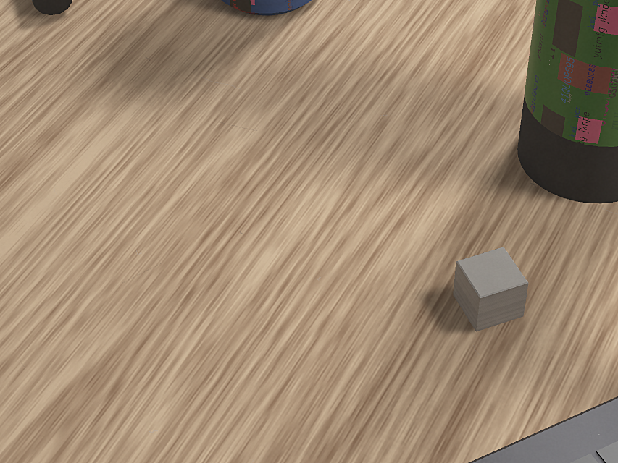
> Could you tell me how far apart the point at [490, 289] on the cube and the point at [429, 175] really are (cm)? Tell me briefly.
About 10.9 cm.
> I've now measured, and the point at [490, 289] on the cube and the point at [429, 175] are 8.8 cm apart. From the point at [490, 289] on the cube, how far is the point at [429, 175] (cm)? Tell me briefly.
8.8 cm
